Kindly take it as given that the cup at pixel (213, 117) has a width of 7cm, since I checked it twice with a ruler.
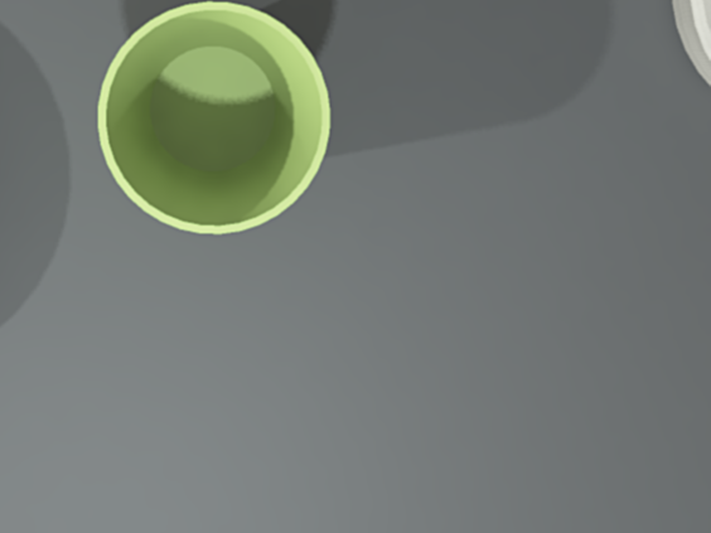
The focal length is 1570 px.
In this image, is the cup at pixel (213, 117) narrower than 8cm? yes
